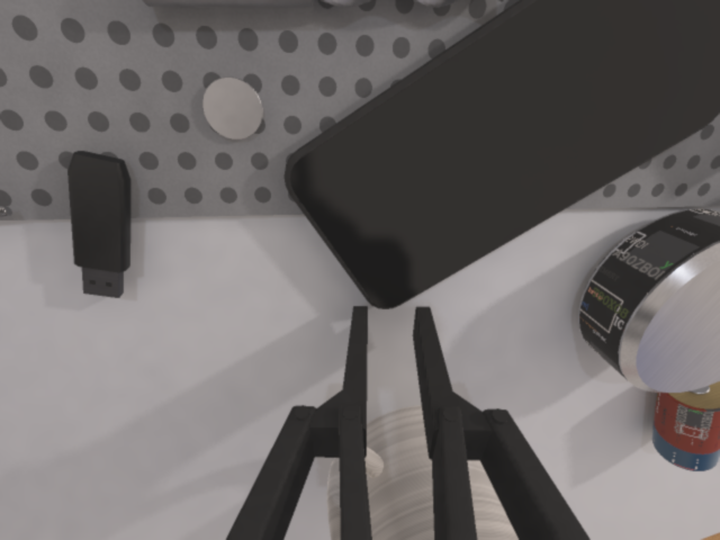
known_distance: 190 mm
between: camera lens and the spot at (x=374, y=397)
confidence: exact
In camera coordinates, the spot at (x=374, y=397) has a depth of 190 mm.
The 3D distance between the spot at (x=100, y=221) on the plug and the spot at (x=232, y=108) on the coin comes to 57 mm.
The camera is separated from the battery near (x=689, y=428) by 203 mm.
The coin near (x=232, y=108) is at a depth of 113 mm.
